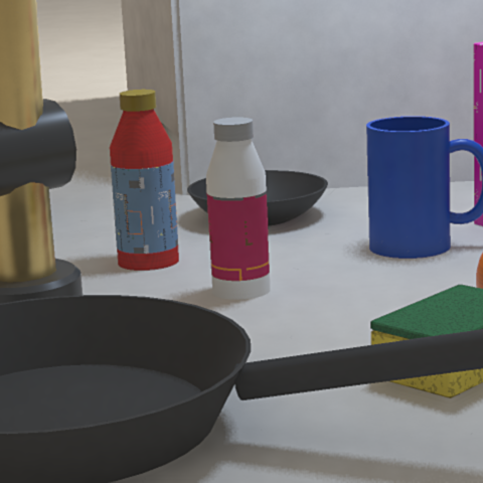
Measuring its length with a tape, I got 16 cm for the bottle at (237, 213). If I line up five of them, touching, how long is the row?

80 cm

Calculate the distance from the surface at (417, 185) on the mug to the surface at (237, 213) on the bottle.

19.7 cm

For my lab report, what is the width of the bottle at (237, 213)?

5 cm

